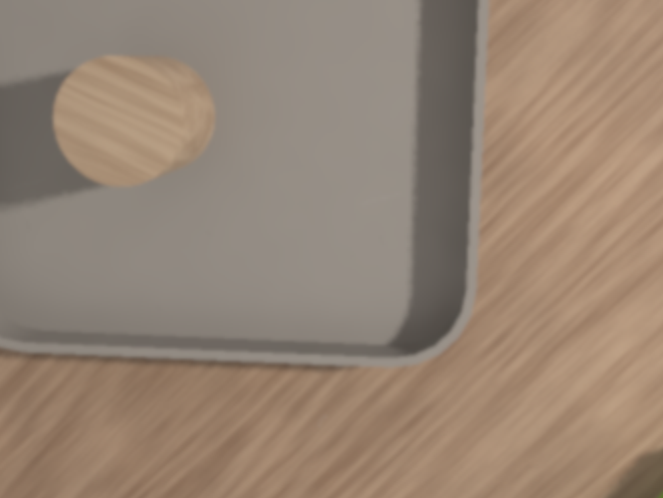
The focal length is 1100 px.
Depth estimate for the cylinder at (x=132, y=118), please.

322 mm

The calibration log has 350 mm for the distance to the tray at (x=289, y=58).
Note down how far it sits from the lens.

350 mm

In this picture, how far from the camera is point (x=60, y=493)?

389 mm

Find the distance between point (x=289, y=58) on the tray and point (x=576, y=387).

143 mm

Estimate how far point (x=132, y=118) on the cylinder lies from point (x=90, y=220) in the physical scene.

60 mm

